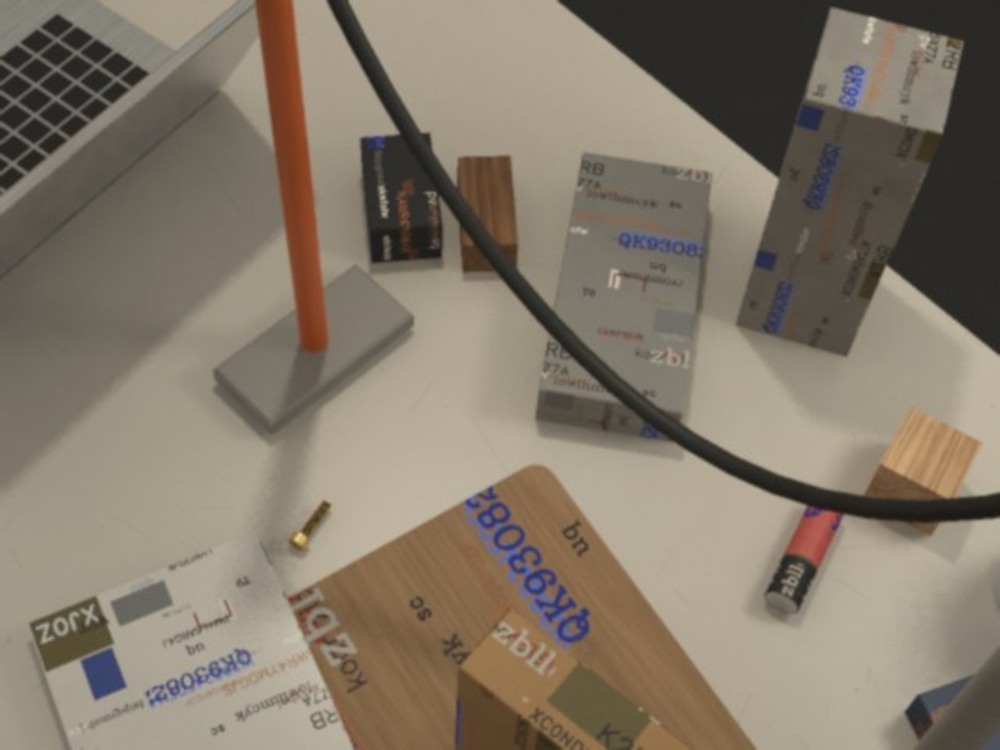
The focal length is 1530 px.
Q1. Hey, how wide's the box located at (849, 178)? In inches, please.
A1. 2.8 in.

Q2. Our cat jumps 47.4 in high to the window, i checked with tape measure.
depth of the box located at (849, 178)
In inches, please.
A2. 32.4 in.

